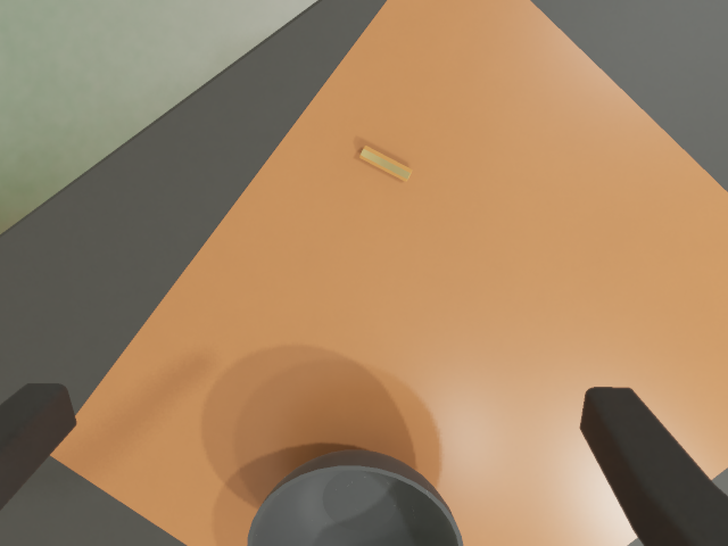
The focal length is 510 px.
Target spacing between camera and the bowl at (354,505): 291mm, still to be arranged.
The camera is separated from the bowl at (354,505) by 366mm.
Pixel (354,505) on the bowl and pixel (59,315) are 239mm apart.
